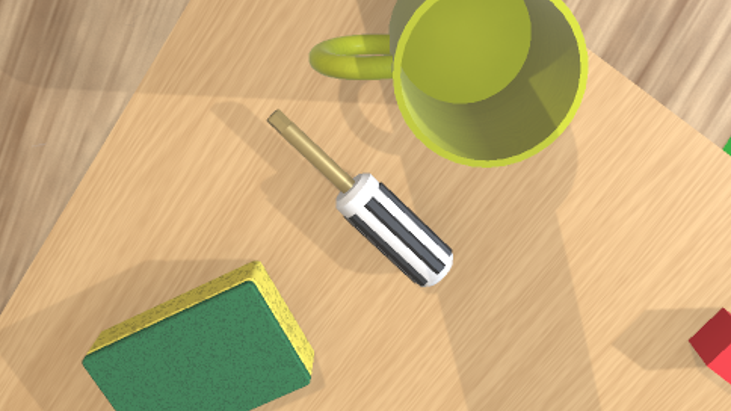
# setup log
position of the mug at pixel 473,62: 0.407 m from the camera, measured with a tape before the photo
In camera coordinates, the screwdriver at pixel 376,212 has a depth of 0.411 m.
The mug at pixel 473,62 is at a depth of 0.407 m.
